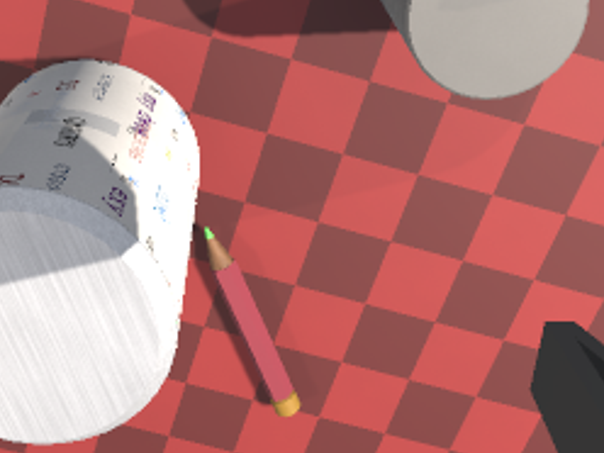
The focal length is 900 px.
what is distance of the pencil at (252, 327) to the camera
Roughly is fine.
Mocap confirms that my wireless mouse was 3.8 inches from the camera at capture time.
Roughly 13 inches.
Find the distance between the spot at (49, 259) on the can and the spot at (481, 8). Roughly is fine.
Somewhere around 5 inches.
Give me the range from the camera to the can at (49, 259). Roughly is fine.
The camera is 8 inches from the can at (49, 259).
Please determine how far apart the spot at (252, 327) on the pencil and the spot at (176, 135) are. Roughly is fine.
~3 inches
